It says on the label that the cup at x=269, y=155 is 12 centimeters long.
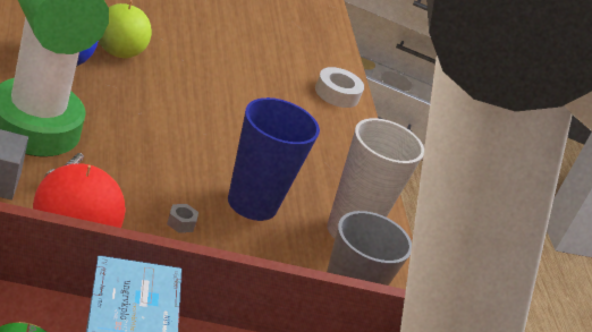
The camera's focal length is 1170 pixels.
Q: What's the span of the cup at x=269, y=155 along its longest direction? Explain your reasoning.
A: Real size = 12.0 cm, as given
No estimate is needed, so the answer is 12.0 cm.
